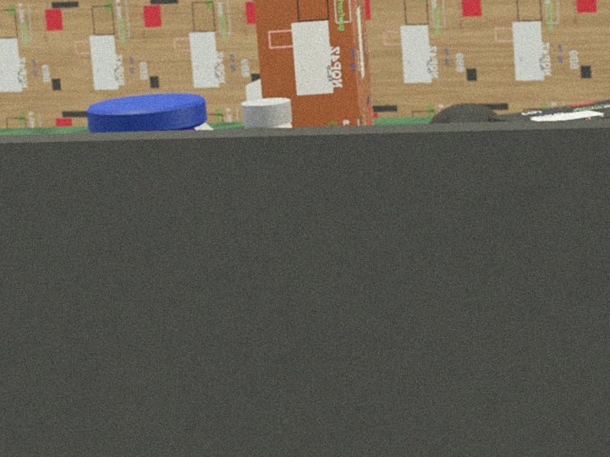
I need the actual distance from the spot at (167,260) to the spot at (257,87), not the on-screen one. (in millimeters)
3742mm
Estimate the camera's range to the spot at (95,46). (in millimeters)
5044mm
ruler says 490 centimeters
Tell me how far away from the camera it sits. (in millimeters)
4900mm
